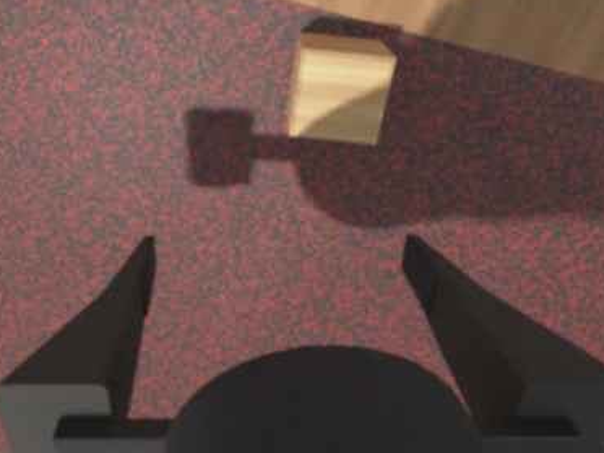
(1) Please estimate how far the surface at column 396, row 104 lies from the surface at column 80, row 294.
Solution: 17.2 centimeters
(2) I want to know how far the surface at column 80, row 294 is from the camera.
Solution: 24.7 centimeters
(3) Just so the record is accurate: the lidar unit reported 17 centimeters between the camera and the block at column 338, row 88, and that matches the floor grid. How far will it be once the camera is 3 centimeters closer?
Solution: 14 centimeters
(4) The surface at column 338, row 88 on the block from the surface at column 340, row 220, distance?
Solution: 7.4 centimeters
